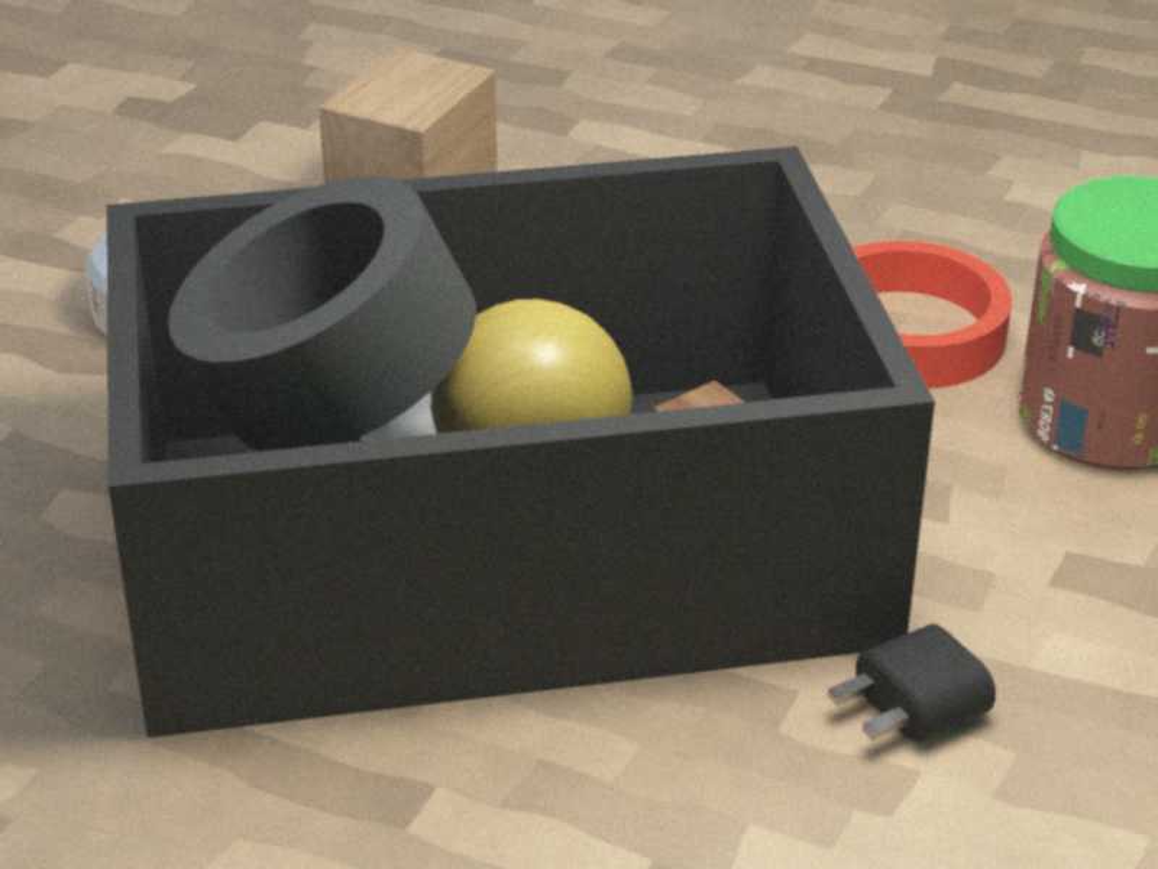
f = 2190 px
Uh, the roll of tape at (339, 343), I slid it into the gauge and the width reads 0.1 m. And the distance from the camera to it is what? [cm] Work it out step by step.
Real span: about 10.0 cm, as given
Opposite edges: (205, 388), (444, 245)
Apparent span = sqrt((444 - 205)^2 + (388 - 245)^2) = 279 px
Distance = focal length * real span / apparent span = 2190 * 10.0 / 279 = 78.5 cm
